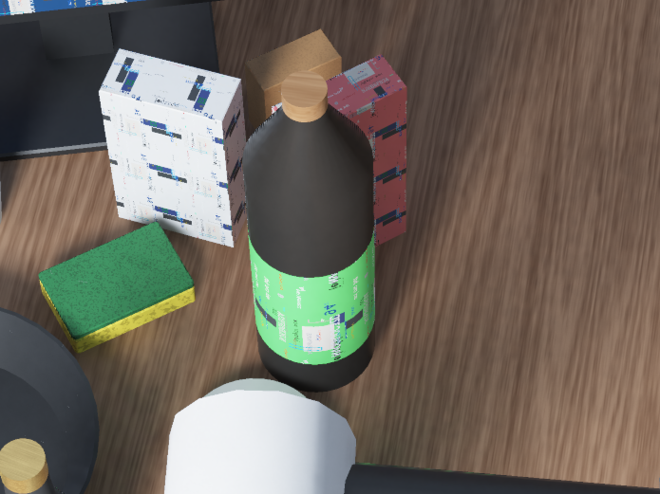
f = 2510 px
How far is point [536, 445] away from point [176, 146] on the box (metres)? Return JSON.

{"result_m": 0.34}

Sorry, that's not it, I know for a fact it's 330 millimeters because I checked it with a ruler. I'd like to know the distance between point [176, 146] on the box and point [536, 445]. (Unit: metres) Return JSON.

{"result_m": 0.33}

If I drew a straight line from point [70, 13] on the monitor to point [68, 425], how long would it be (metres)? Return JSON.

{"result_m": 0.33}

